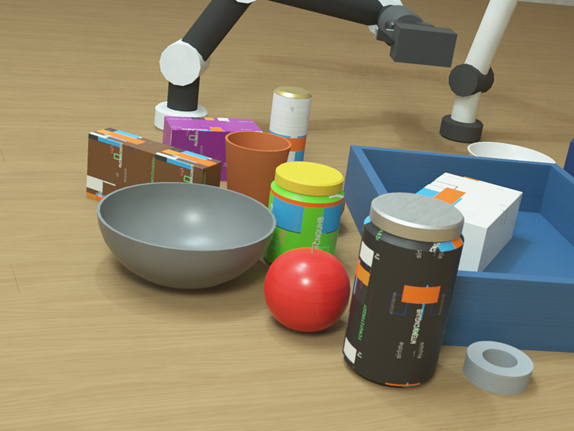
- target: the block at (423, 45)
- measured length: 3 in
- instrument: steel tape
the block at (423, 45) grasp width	2 in.
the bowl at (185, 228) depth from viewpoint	30 in.
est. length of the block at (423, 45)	3 in.
